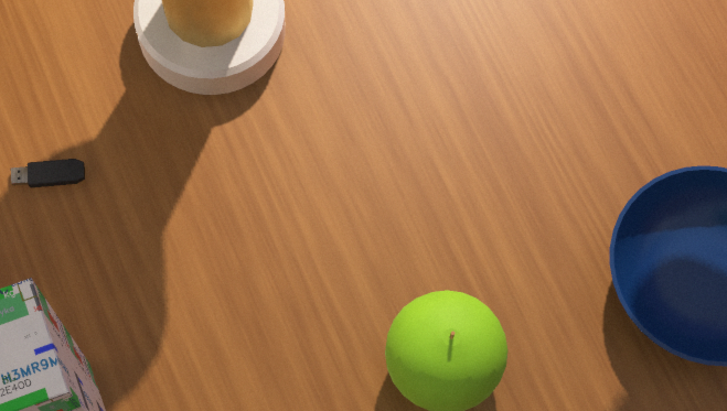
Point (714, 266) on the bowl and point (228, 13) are 15 inches apart.
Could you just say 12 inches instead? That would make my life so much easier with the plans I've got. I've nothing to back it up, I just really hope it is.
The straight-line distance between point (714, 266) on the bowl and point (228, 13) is 15 inches.
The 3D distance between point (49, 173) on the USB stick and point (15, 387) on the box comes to 11 inches.
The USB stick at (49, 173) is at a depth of 37 inches.
